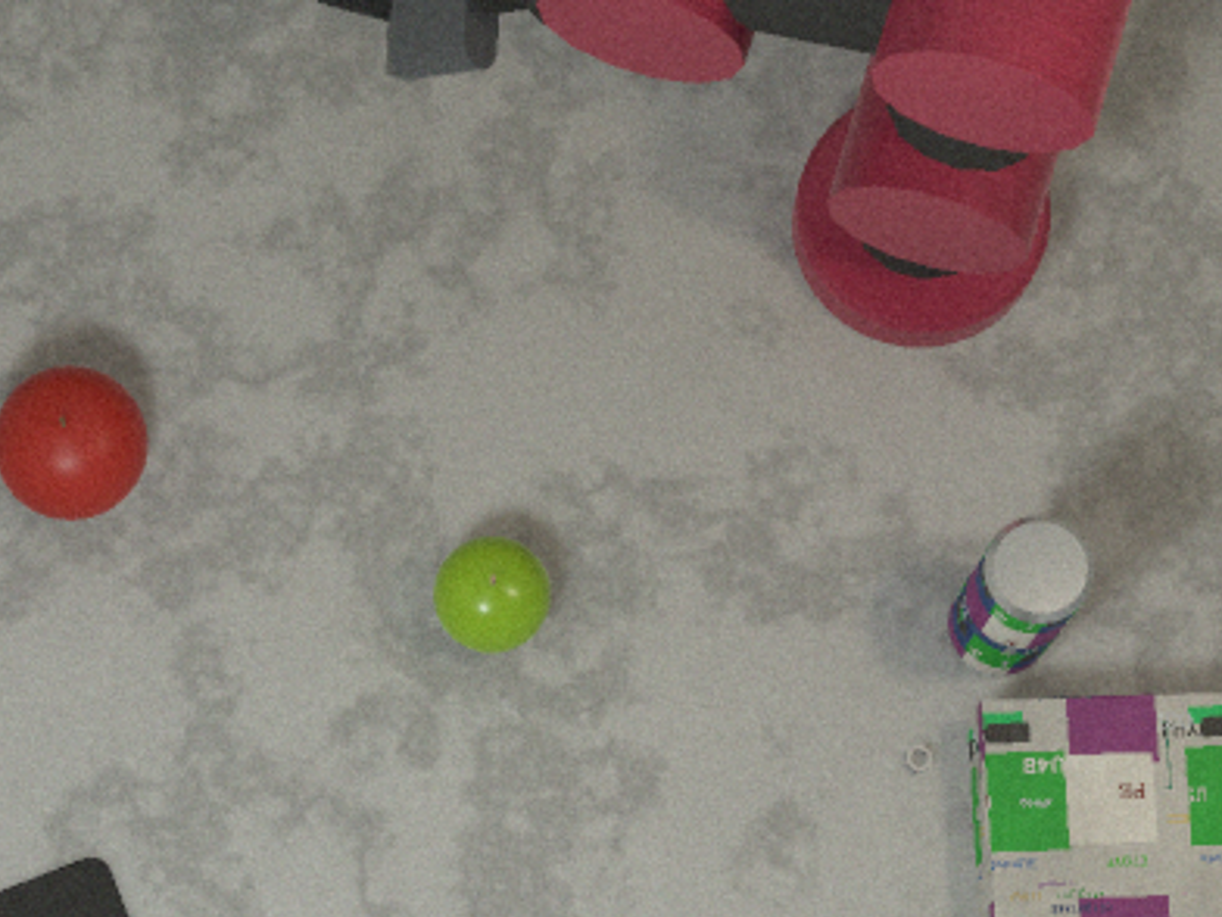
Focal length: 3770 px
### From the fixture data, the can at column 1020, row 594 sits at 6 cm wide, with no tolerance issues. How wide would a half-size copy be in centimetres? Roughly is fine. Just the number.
3

